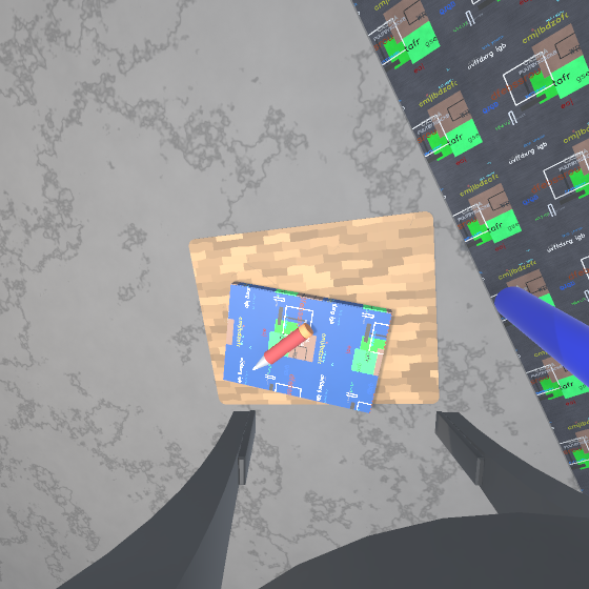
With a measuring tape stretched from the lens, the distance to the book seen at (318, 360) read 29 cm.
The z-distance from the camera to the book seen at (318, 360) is 29 cm.
